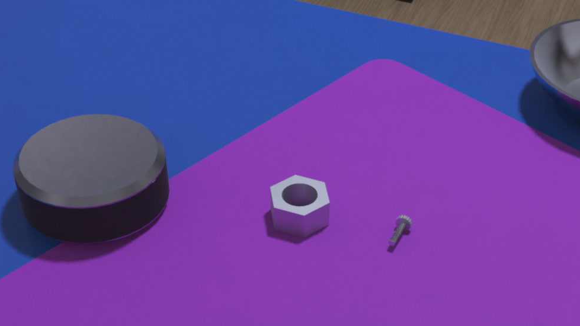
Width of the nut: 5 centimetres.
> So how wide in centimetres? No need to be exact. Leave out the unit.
5
